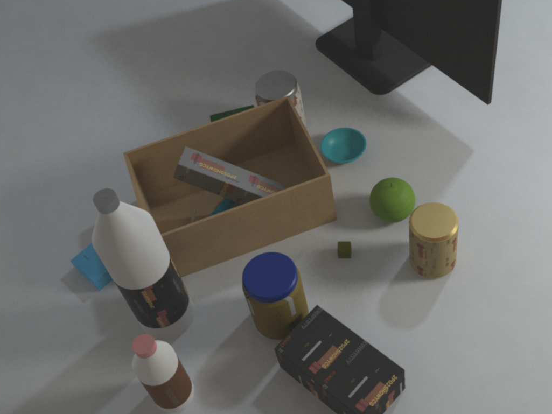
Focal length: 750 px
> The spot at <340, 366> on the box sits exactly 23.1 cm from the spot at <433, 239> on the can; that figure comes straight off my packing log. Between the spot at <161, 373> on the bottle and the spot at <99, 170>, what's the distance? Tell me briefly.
Straight line: 53.4 cm.
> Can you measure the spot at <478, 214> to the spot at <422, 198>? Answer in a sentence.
I get 9.8 cm.
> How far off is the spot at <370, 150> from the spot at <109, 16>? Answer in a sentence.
It comes to 73 cm.
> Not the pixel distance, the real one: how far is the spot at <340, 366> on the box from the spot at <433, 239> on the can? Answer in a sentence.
It comes to 23.1 cm.
